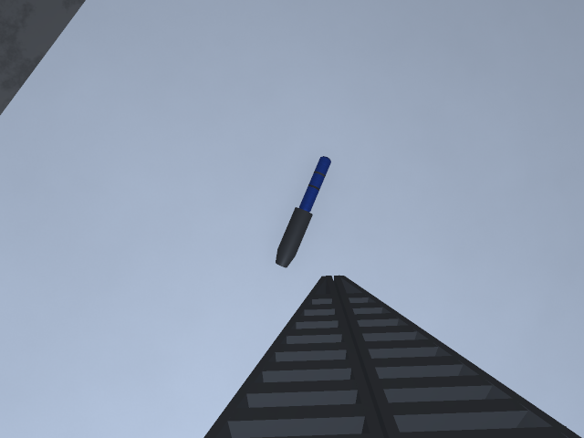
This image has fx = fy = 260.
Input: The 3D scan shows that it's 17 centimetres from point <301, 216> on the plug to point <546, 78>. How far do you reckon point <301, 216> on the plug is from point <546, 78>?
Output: 17 centimetres
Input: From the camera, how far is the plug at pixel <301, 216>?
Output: ~13.1 centimetres
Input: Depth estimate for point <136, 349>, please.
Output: ~13.3 centimetres
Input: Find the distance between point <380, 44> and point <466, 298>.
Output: ~15.3 centimetres
